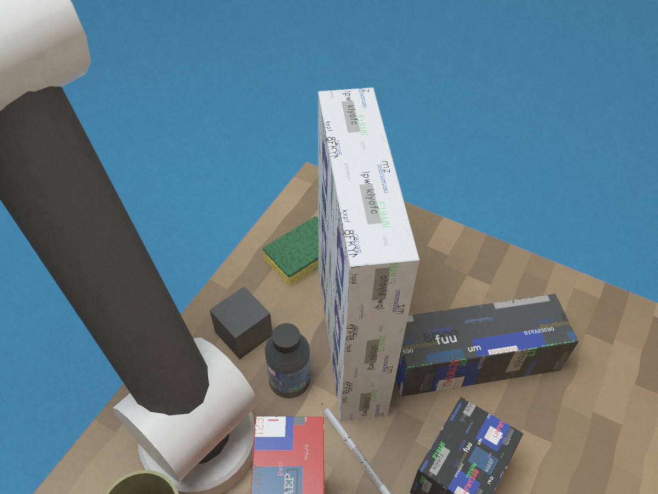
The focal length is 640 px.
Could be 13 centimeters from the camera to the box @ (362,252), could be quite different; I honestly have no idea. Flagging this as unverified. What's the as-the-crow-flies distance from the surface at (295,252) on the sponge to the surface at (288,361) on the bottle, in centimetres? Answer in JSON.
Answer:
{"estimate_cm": 19.7}
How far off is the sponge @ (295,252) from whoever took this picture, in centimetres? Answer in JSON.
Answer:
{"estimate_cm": 84.3}
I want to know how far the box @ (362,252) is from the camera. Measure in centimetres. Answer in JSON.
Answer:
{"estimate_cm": 50.2}
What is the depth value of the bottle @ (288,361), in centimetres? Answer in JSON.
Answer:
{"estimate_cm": 68.4}
